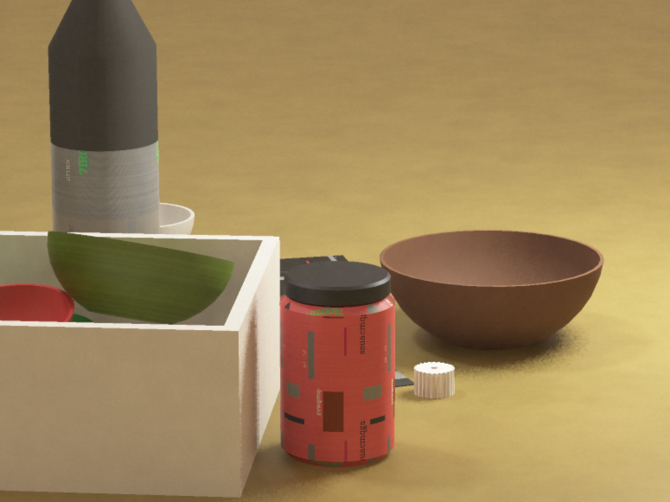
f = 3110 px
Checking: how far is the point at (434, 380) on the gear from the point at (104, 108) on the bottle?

about 0.36 metres

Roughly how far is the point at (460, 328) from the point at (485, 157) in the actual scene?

about 0.72 metres

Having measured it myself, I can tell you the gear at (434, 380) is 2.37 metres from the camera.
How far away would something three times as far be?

7.11 metres

